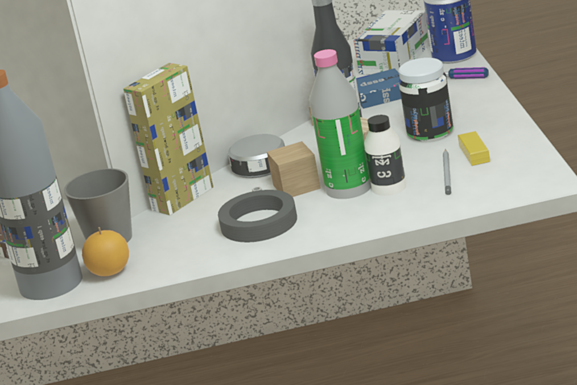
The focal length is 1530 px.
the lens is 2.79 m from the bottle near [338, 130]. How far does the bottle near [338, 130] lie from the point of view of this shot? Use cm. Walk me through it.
Depth ~ 279.0 cm (given)
There's nothing to calculate: the depth is 279.0 cm.
